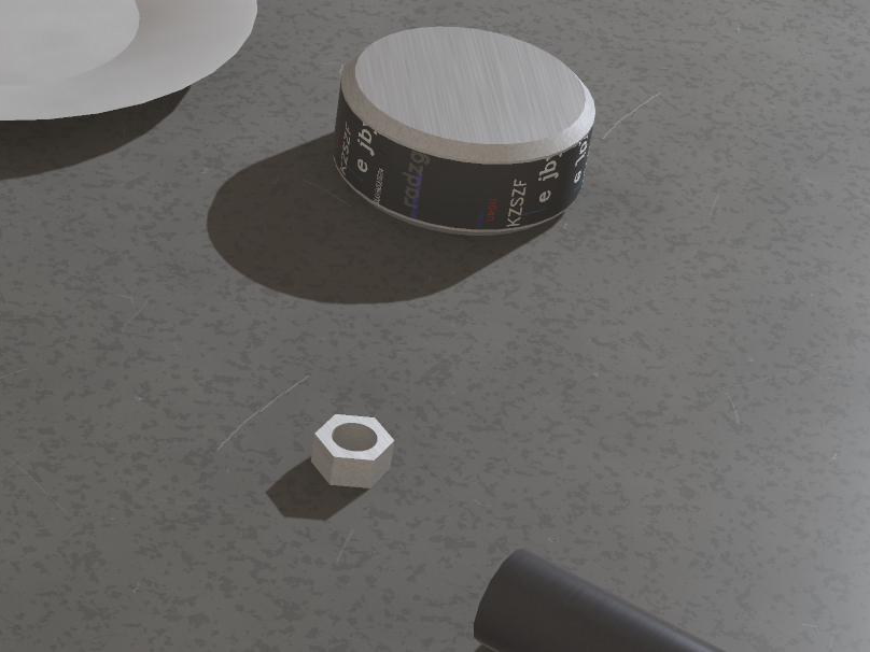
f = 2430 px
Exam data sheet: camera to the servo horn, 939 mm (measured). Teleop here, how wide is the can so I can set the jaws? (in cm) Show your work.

Depth ≈ 79.5 cm
Endpoints: (337, 108), (587, 153)
Span in pixels = √((587 − 337)² + (153 − 108)²) = 254 px
Real span = depth × span in pixels ÷ focal length = 79.5 × 254 ÷ 2430 = 8.3 cm
